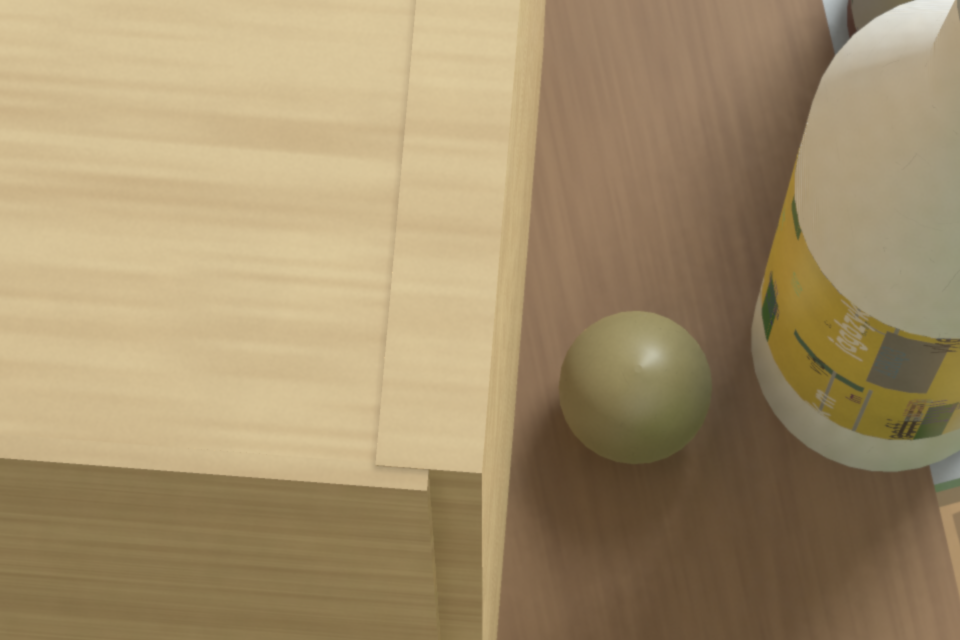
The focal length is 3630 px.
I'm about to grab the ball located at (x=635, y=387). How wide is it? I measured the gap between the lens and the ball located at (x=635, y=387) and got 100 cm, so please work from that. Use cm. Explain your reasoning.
Distance from the camera ~ 100.0 cm (given)
Edges: (559, 387), (711, 387)
Span in the image = 711 - 559 = 152 px
Physical span = distance from the camera * span in the image / focal length = 100.0 * 152 / 3630 = 4.2 cm
